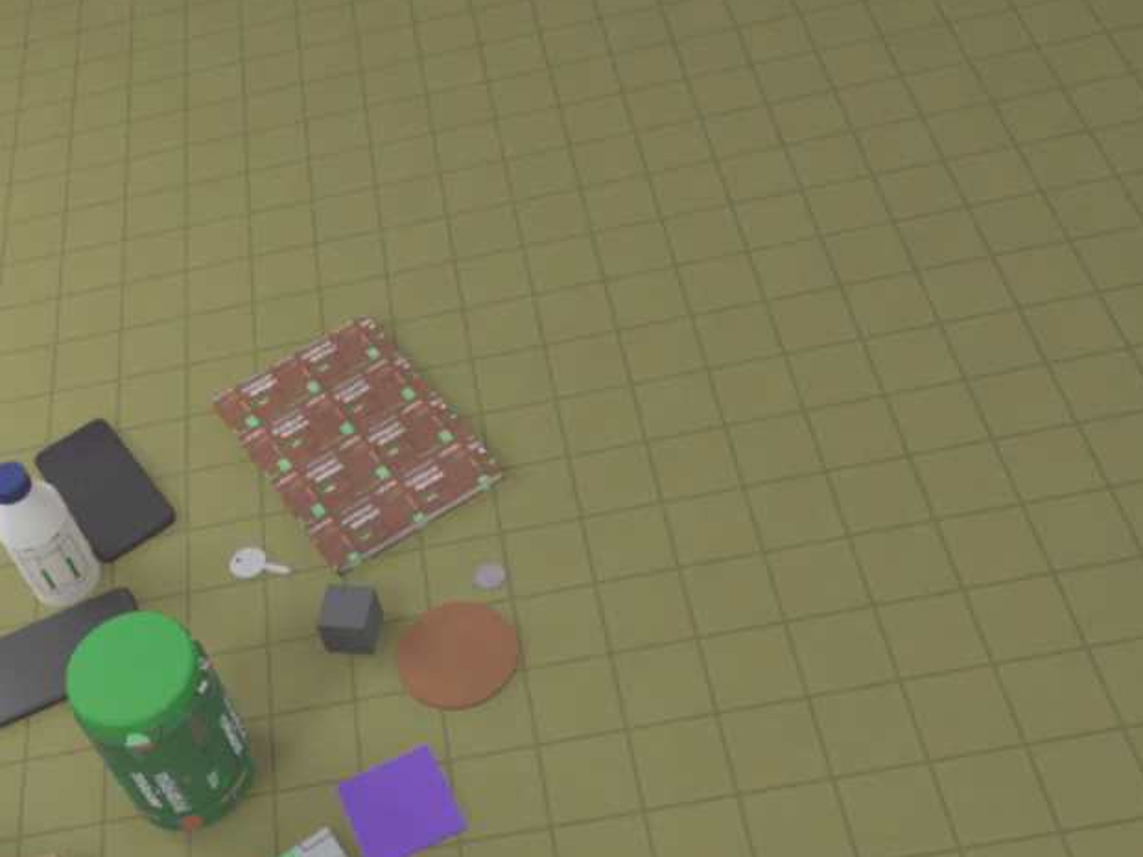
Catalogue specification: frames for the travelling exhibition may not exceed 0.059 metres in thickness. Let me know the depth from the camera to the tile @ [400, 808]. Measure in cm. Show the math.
True size: about 6.6 cm
Edge pixels: (355, 828), (447, 786)
Size in pixels = sqrt((447 - 355)^2 + (828 - 786)^2) = 101 px
Focal length: about 1560 px
Distance = focal length * true size / size in pixels = 1560 * 6.6 / 101 = 101.9 cm
